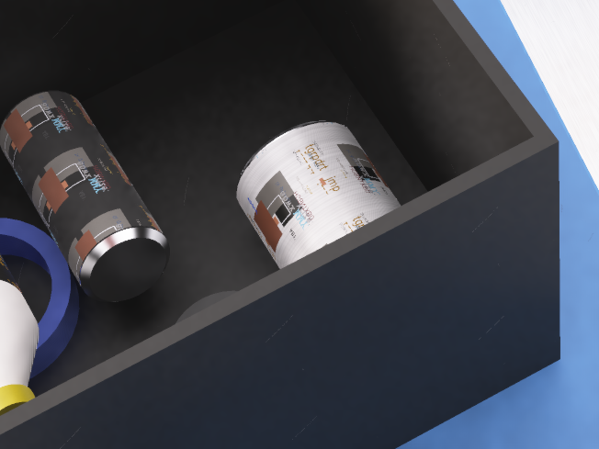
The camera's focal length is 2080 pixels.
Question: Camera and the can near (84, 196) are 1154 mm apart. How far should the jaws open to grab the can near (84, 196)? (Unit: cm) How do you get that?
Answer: Depth = 115.4 cm (from the question)
Opposite edges: (43, 219), (123, 172)
Size in pixels = √((123 - 43)² + (219 - 172)²) = 93 px
Physical size = depth · size in pixels / focal length = 115.4 · 93 / 2080 = 5.2 cm
